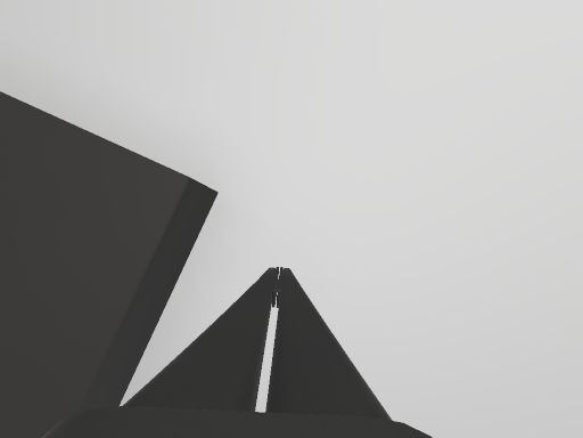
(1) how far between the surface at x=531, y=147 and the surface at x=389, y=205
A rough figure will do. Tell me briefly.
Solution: Roughly 0.09 meters in a straight line.
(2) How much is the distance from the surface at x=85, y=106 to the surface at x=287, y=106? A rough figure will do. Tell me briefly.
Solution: Straight line: 0.12 meters.
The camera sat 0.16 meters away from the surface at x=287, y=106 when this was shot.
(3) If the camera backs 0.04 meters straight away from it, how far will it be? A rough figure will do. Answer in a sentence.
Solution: That comes to 0.2 meters.
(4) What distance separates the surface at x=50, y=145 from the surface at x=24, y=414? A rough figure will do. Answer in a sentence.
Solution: It comes to 0.11 meters.
